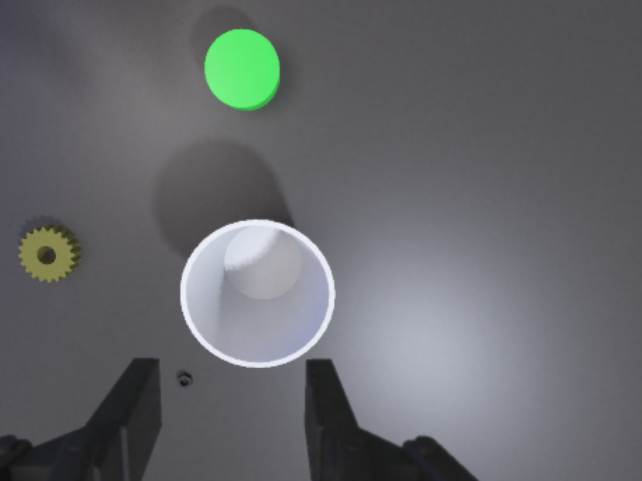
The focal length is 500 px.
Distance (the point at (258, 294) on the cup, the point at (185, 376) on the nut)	8.2 cm.
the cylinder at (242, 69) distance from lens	28.3 cm.
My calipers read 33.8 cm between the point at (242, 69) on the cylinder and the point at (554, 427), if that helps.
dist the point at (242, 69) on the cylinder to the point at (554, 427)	33.8 cm.
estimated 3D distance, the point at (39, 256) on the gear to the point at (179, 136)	12.5 cm.
